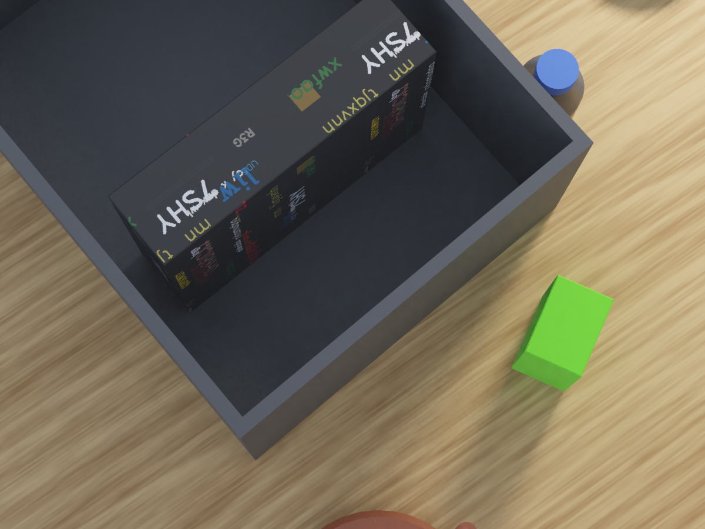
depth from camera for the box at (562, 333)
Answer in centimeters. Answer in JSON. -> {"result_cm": 100.4}
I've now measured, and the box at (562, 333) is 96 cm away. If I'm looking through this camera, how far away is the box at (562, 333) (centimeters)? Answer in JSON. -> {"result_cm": 96}
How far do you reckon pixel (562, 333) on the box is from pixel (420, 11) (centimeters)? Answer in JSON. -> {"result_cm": 23.9}
